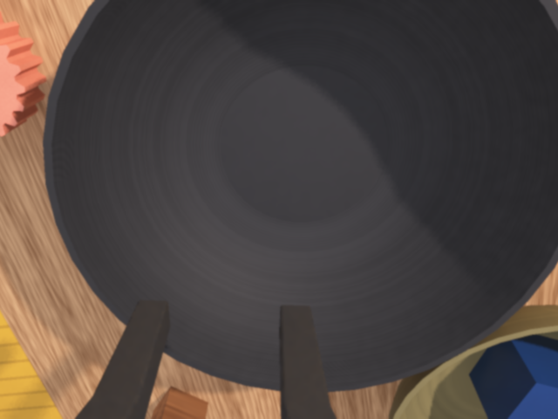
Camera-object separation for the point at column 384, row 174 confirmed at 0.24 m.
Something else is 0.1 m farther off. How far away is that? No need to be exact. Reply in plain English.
It works out to 0.34 m.
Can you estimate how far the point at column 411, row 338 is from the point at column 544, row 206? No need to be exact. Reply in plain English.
The vector from the point at column 544, row 206 to the point at column 411, row 338 has a length of 0.08 m.
